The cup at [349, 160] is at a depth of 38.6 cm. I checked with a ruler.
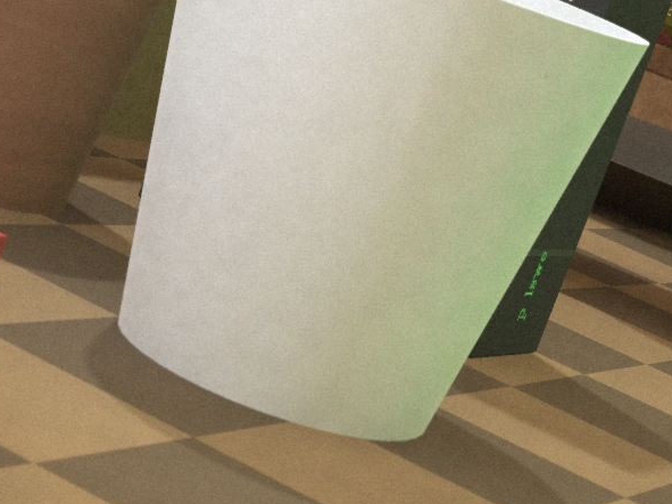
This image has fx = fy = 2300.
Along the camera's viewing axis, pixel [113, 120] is 61.4 cm out.
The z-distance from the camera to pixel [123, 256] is 48.2 cm.
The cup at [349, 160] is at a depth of 38.6 cm.
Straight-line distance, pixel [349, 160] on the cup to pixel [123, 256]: 10.8 cm.
